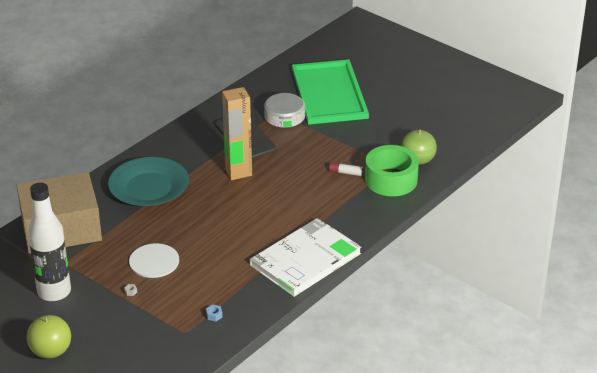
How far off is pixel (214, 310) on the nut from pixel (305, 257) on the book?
0.21 metres

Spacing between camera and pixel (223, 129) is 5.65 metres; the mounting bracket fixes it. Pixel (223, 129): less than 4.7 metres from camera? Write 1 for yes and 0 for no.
0

